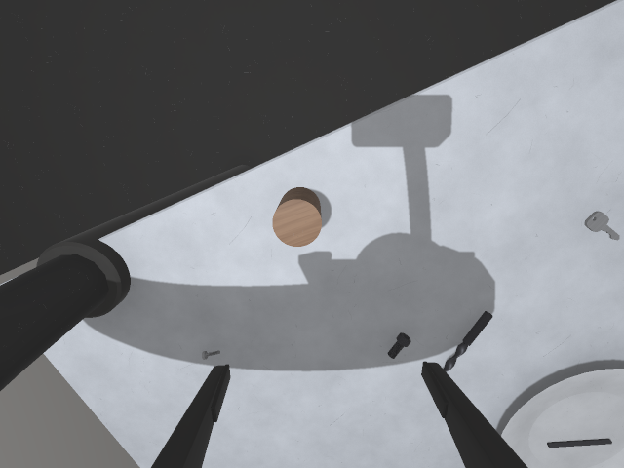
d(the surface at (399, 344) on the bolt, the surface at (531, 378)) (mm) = 182
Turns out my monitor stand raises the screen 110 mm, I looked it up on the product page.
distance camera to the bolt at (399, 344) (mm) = 358
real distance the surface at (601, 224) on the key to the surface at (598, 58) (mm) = 159
